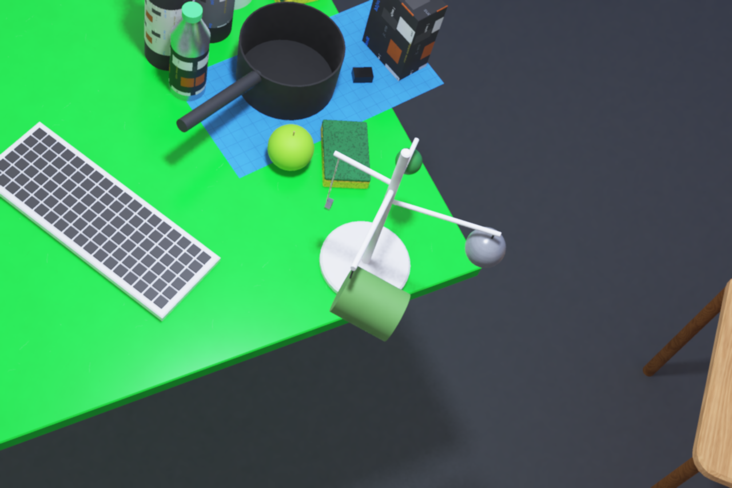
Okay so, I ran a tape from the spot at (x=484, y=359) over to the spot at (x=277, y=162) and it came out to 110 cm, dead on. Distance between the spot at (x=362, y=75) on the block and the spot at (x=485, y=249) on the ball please From the spot at (x=362, y=75) on the block to the spot at (x=485, y=249) on the ball it is 55 cm.
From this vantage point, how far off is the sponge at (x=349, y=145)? Along the camera's viewing axis, the sponge at (x=349, y=145) is 204 cm out.
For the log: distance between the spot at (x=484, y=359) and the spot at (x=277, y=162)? A straight line from the spot at (x=484, y=359) to the spot at (x=277, y=162) would be 110 cm long.
